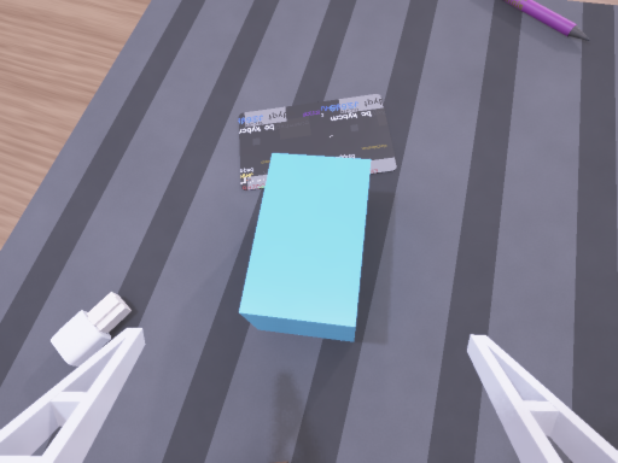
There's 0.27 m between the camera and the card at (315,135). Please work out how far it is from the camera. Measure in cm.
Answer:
Depth: 27 cm.
